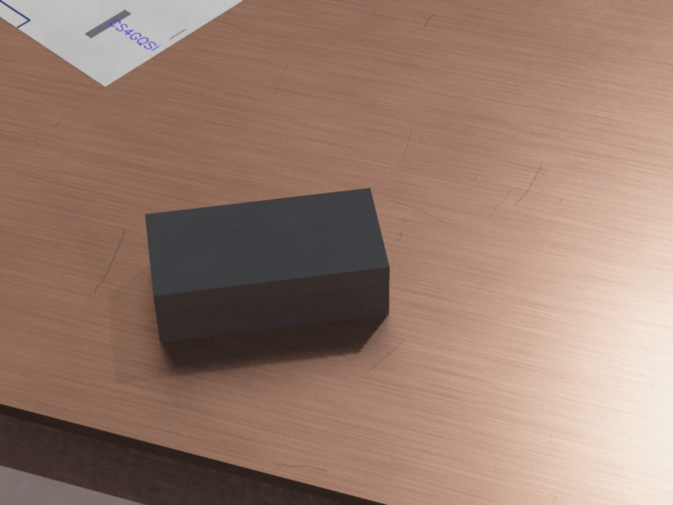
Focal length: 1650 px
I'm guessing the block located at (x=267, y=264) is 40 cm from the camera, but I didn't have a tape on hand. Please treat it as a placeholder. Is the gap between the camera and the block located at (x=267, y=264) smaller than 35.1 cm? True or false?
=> false
